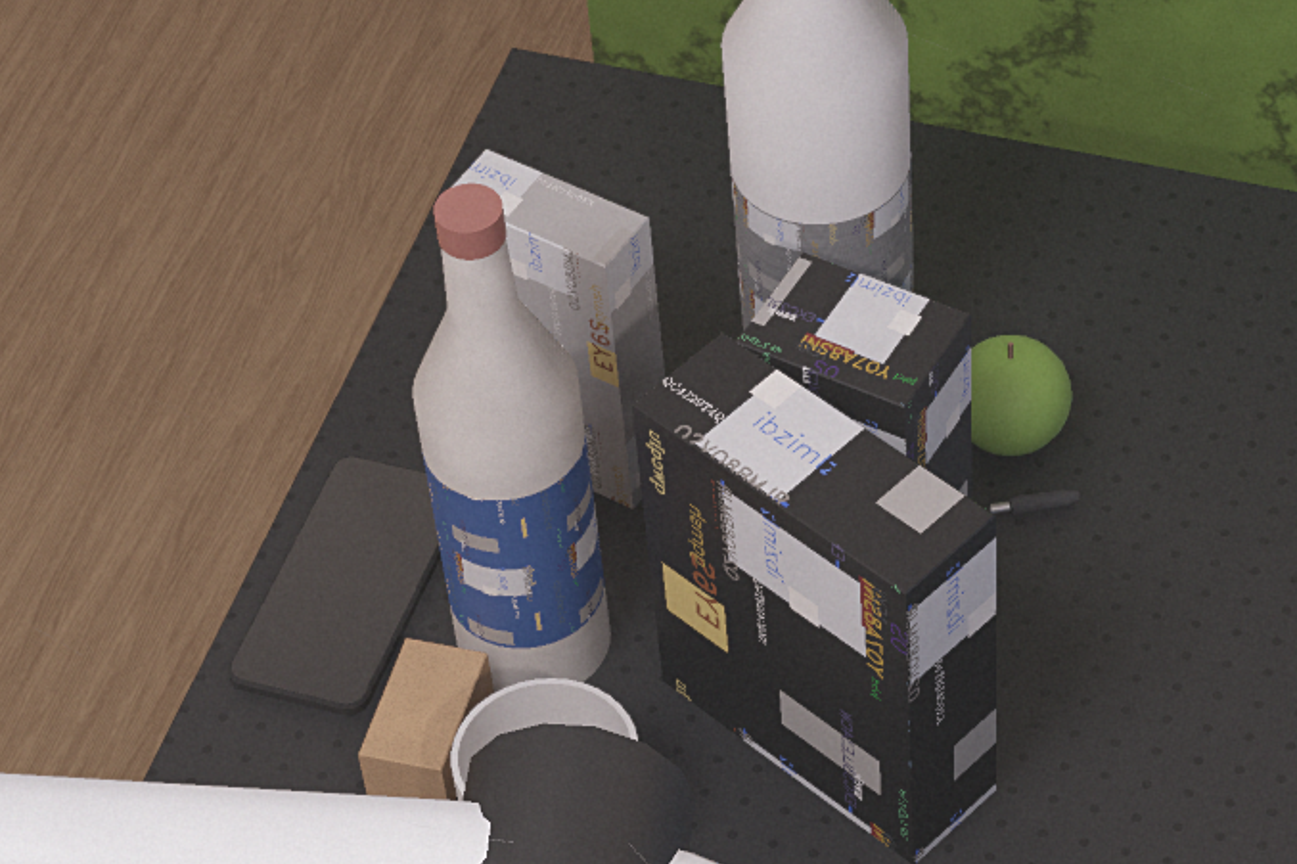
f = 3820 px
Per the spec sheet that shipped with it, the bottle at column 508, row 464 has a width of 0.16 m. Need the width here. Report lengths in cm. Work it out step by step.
Physical size = 16.0 cm, as given
There's nothing to calculate: the width is 16.0 cm.
